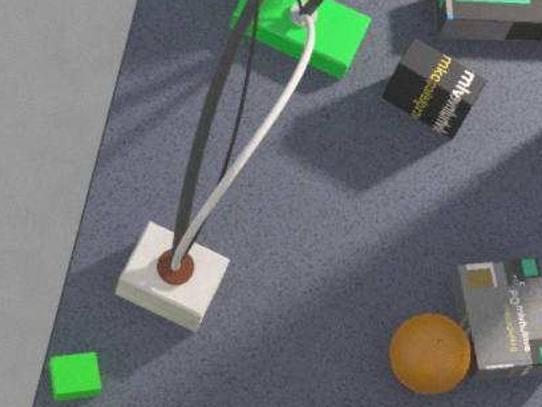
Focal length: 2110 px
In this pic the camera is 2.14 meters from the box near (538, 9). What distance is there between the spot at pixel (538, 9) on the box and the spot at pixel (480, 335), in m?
0.36 meters

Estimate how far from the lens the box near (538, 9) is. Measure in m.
2.14 meters

